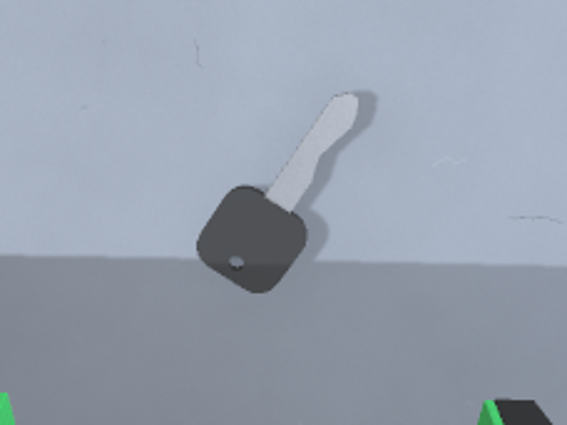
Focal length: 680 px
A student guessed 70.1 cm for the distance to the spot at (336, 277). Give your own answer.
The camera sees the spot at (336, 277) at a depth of 17.6 cm.
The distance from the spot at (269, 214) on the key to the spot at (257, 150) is 1.6 cm.
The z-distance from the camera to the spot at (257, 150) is 16.7 cm.
